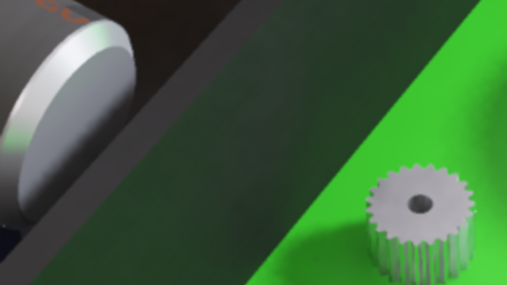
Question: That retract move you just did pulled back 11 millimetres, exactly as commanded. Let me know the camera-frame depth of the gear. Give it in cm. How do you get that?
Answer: Physical size ~ 2.6 cm
Opposite edges: (366, 229), (473, 223)
Size in the image = sqrt((473 - 366)**2 + (229 - 223)**2) = 107 px
Focal length ~ 2600 px
Distance = focal length * physical size / size in the image = 2600 * 2.6 / 107 = 63.2 cm
